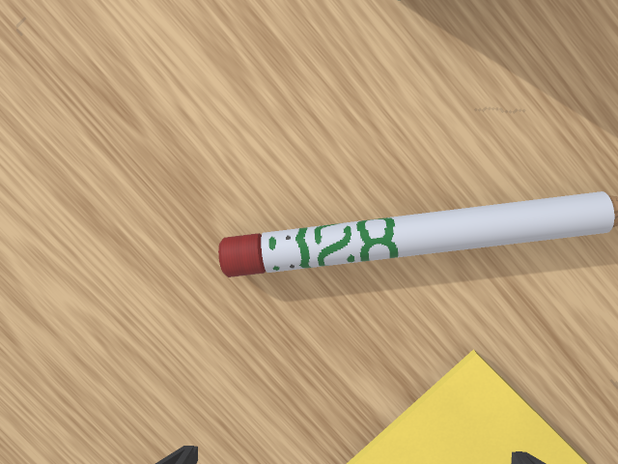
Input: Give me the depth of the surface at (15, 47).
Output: Its depth is about 13.9 centimetres.
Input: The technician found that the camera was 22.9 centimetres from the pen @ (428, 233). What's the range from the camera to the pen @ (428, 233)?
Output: 22.9 centimetres, as you mentioned.
